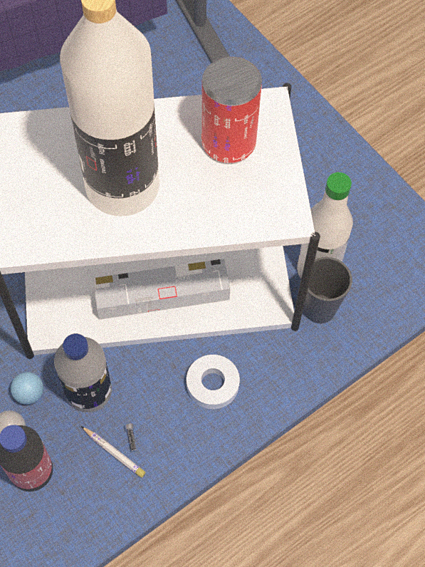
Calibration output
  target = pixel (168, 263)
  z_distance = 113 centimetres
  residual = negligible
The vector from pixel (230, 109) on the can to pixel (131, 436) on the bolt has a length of 37.6 centimetres.
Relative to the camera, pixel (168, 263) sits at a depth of 113 centimetres.
